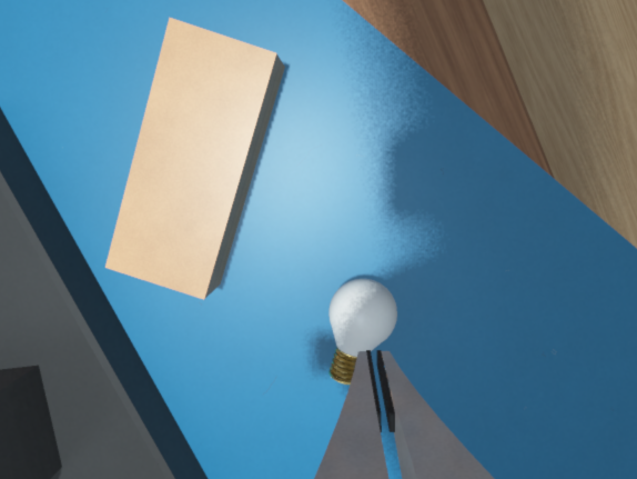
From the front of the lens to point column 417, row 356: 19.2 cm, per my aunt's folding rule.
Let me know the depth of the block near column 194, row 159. 16.2 cm
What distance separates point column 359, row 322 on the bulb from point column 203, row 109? 9.4 cm
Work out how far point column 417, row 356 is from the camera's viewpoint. 19.2 cm
